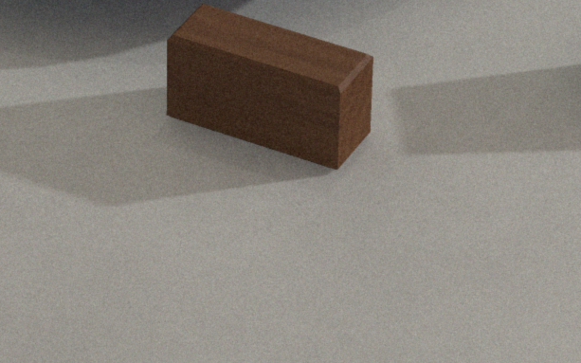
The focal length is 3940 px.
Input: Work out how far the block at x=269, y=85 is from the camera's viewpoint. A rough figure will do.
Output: 40 inches
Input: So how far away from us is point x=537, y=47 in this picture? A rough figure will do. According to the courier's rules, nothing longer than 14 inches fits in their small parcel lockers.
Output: 42 inches
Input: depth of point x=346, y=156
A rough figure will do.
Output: 40 inches
